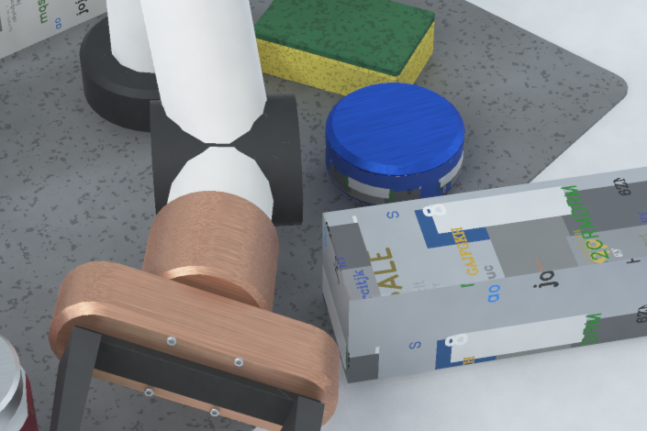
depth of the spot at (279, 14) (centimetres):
113.3
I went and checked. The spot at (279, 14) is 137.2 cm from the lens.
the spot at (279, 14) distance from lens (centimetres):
137.2
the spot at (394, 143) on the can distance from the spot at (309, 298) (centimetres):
13.7
